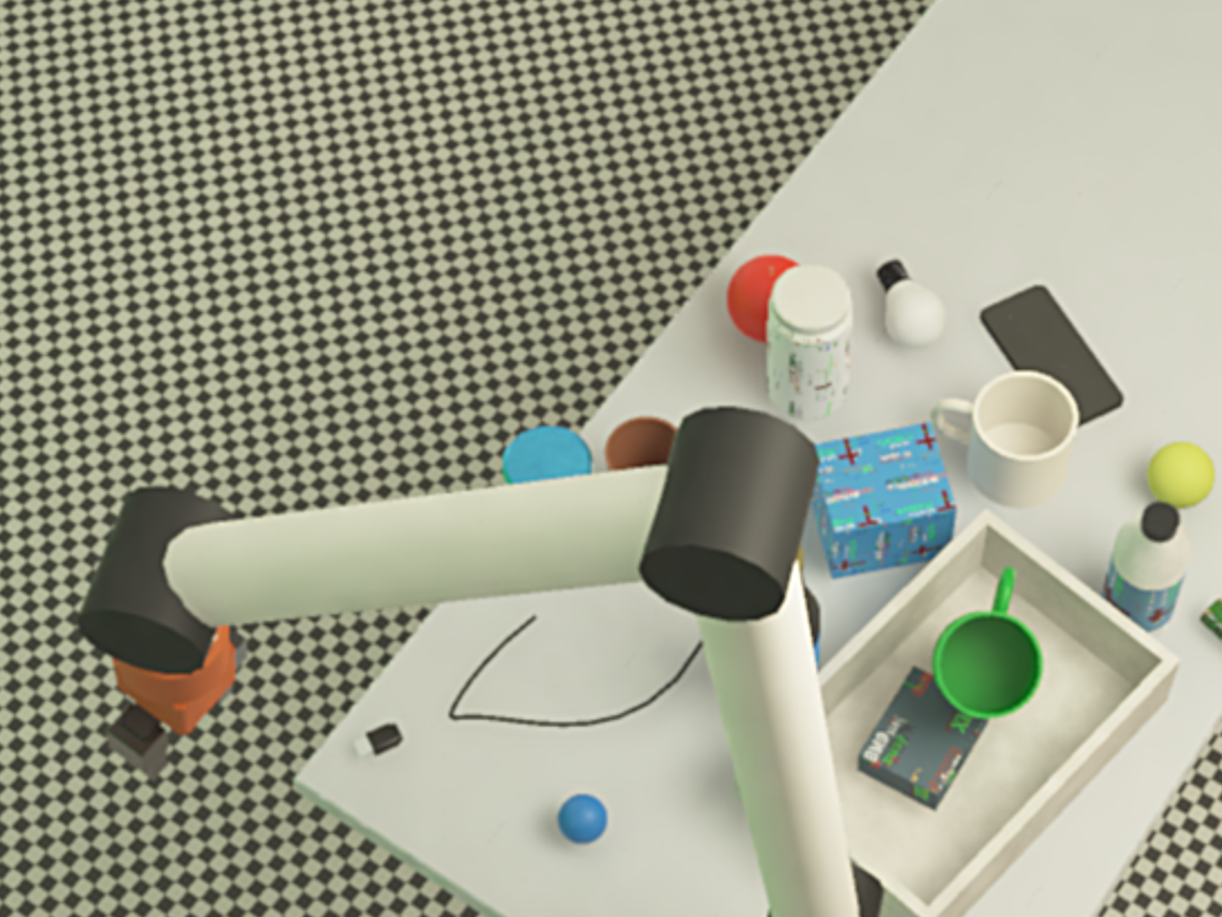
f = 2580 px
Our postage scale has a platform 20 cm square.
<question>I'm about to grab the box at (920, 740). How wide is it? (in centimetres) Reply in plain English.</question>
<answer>7 cm wide.</answer>
